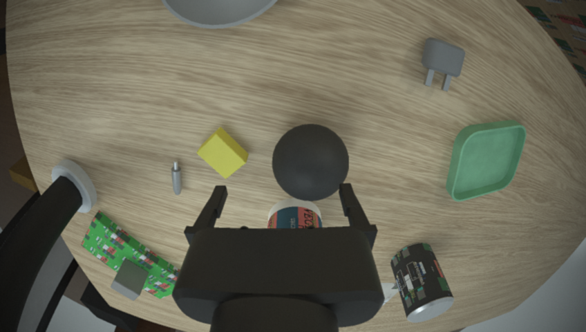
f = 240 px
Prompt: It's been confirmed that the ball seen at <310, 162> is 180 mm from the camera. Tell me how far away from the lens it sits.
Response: 180 mm.

